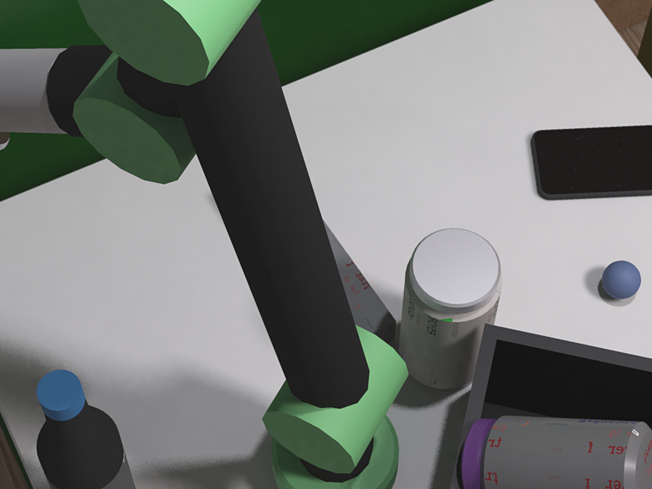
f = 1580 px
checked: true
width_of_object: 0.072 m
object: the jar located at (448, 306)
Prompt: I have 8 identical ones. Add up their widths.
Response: 0.576 m

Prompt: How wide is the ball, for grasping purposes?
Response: Approx. 0.032 m

